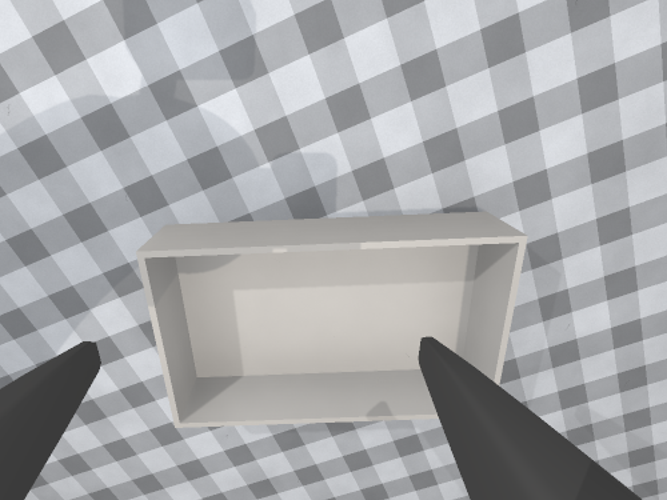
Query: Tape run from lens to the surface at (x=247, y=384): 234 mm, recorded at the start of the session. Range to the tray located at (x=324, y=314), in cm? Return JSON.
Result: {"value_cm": 22.8}
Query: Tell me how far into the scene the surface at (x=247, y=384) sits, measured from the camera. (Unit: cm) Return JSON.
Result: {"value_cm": 23.4}
